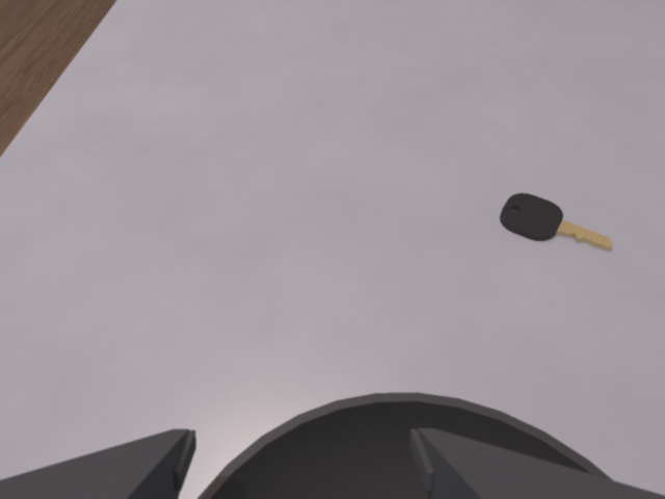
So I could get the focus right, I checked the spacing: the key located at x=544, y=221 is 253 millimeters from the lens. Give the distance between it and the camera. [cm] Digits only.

25.3

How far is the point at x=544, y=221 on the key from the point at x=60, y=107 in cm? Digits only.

30.5

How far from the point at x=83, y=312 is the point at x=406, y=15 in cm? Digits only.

32.4

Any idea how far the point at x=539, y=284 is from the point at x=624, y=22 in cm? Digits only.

26.5

